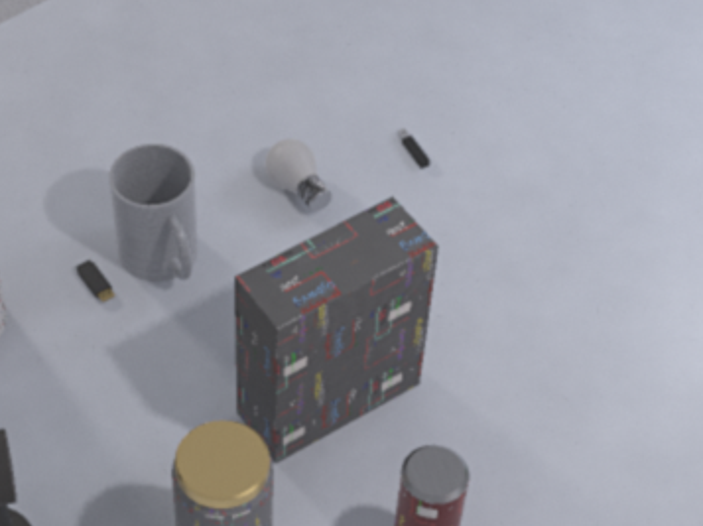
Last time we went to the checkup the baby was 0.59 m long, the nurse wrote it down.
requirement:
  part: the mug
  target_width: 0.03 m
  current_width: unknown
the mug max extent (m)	0.13
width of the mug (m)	0.08
